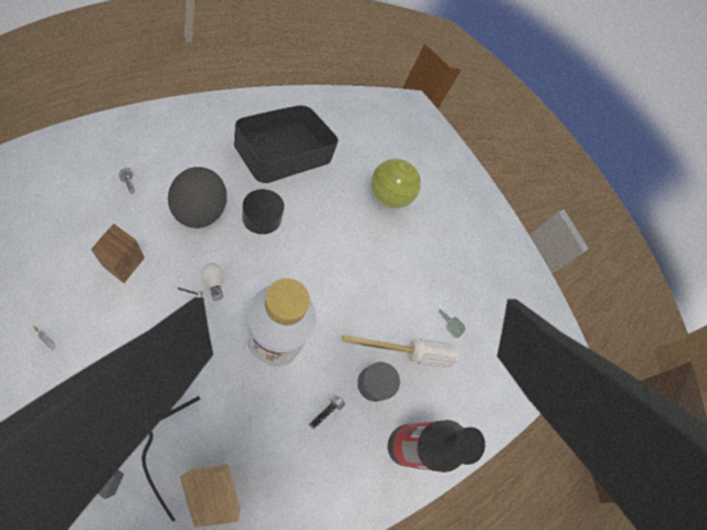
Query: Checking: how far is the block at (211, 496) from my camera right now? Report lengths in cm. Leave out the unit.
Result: 18
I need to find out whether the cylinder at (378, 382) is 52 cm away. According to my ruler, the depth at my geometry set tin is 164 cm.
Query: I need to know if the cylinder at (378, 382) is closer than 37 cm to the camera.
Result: Yep
